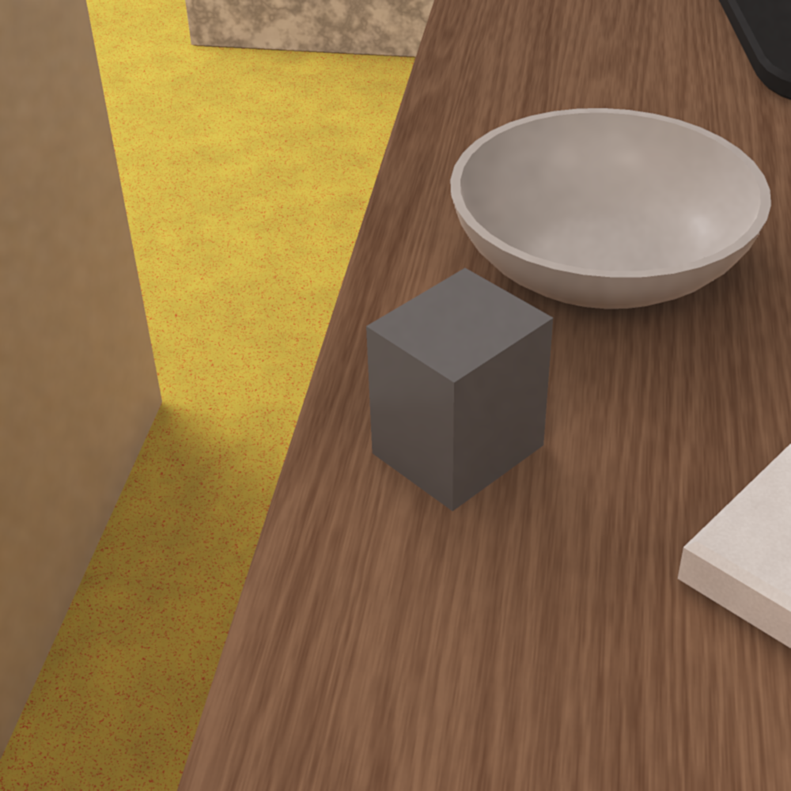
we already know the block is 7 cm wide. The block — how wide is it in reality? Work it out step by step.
Physical span = 7.0 cm (from the question)
There's nothing to calculate: the width is 7.0 cm.
